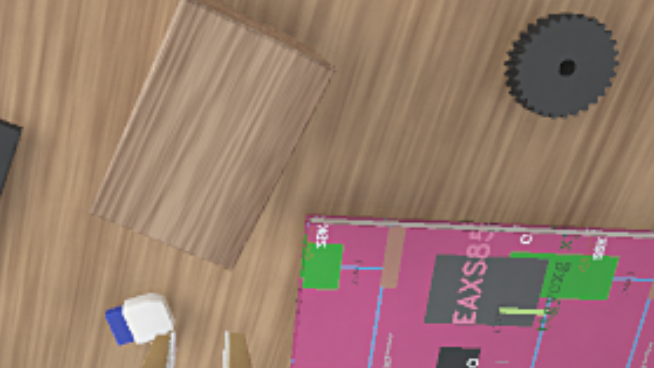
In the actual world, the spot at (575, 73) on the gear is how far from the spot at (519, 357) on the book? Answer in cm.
15.2 centimeters
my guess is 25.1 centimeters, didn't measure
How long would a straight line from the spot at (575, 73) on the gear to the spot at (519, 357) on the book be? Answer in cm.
15.2 centimeters
